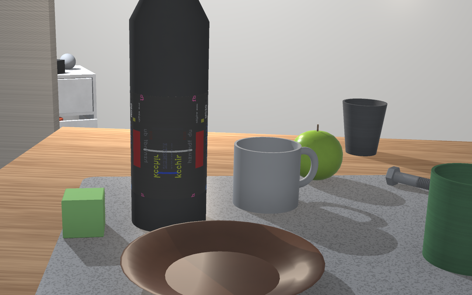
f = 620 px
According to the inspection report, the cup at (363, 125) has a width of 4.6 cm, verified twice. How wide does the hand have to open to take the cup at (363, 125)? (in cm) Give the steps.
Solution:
True size = 4.6 cm (as stated)
Answer: 4.6 cm
